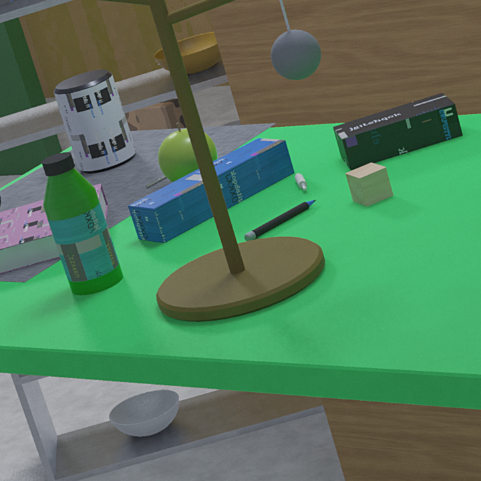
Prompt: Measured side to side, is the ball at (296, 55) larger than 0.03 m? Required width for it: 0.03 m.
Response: yes

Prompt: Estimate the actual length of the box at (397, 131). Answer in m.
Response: I'd say 0.13 m.

